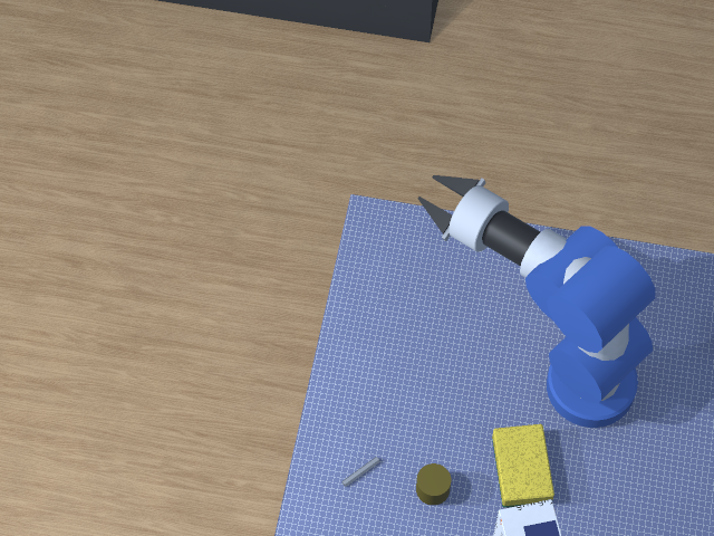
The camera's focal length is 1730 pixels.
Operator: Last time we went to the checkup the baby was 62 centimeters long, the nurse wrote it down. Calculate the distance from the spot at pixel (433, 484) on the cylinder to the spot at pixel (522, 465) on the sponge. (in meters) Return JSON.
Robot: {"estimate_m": 0.13}
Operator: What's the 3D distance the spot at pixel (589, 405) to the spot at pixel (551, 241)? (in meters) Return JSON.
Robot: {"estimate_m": 0.25}
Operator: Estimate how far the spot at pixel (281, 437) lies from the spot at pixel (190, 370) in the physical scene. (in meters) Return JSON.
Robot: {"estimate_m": 0.23}
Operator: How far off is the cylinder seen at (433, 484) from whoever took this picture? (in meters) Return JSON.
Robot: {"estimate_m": 2.38}
